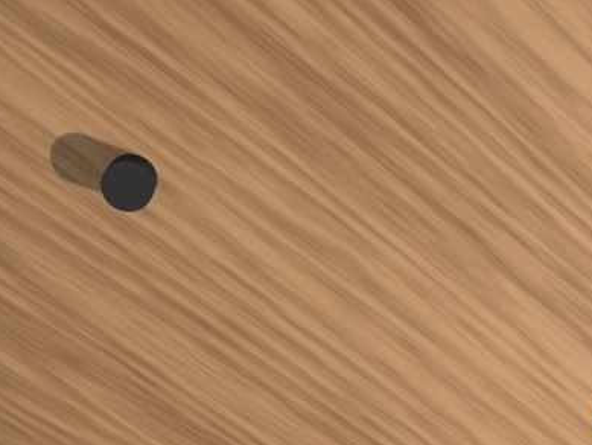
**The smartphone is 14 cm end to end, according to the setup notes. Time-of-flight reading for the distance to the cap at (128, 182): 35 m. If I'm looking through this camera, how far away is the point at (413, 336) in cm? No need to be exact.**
Approximately 41 cm

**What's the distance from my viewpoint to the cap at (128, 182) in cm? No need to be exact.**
That 35 m doesn't fit this picture. I'd estimate 35 cm.

